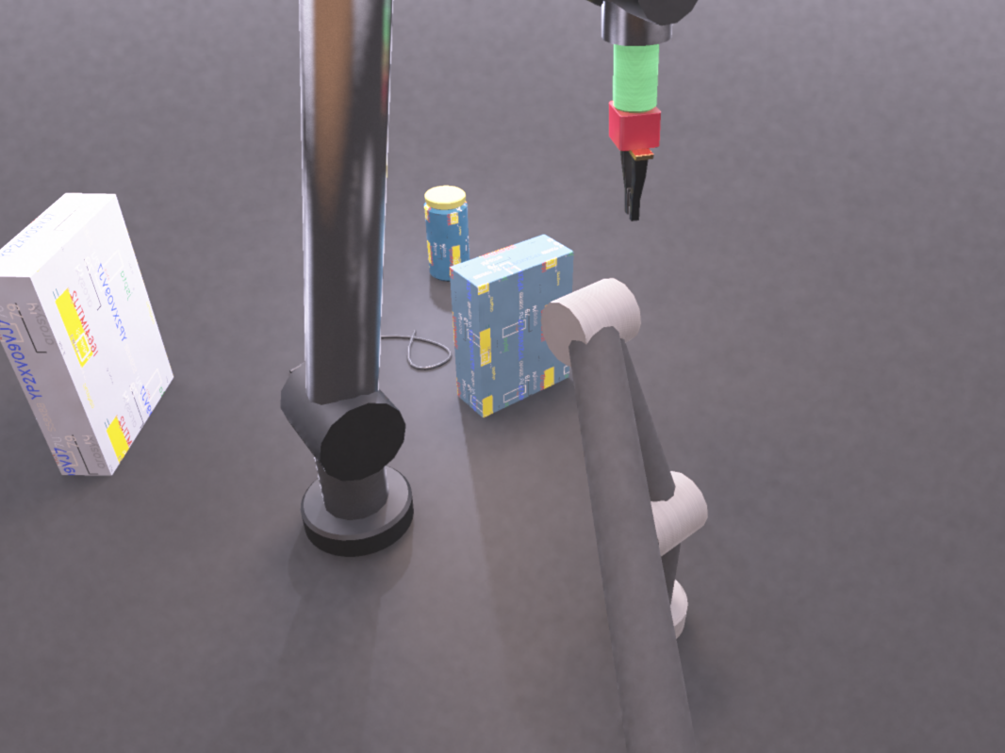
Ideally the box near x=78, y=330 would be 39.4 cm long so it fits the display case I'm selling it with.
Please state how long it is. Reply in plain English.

Along its longest axis, the box near x=78, y=330 measures 29.2 cm.

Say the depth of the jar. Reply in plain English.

The distance from the camera to the jar is 135.7 cm.

